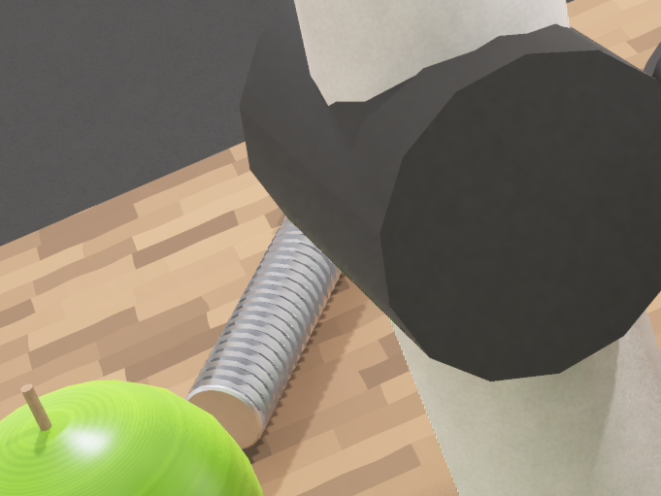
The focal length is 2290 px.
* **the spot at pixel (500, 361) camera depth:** 35.9 cm
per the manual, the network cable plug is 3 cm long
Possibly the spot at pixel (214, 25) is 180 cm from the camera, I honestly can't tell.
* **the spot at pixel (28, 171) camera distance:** 237.7 cm
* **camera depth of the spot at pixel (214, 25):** 252.3 cm
